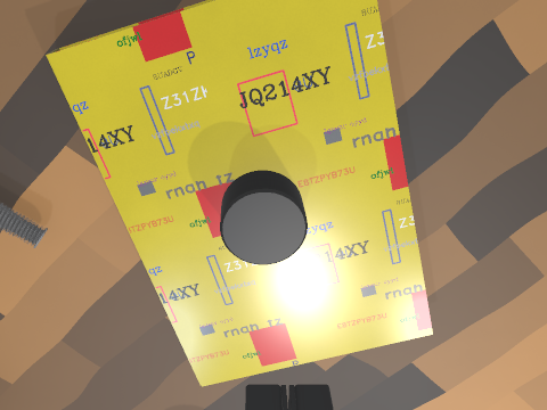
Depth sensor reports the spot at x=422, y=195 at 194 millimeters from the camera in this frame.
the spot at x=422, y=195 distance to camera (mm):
194
